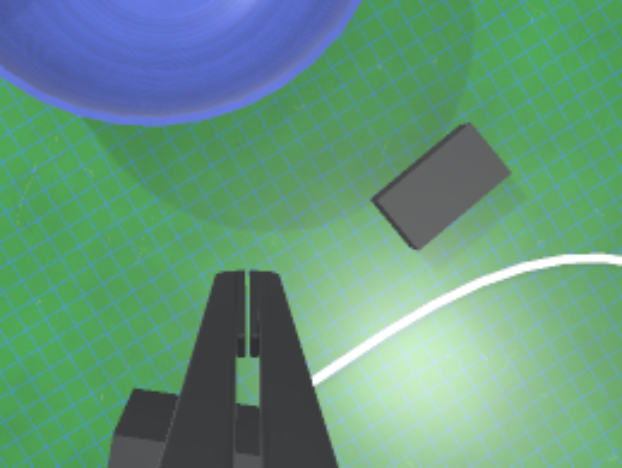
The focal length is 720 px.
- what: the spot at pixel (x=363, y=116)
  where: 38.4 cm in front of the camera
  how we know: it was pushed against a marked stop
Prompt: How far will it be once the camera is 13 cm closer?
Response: 25.4 cm

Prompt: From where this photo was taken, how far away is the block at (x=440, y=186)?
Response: 37.2 cm

